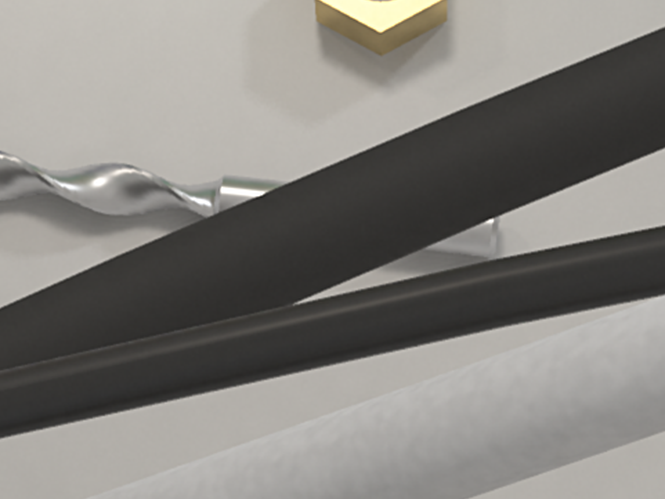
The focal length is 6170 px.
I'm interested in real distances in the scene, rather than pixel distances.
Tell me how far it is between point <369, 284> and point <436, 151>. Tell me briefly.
Around 172 millimetres, point to point.

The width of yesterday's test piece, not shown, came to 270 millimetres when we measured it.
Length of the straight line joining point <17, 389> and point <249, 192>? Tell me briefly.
About 258 millimetres, straight-line.

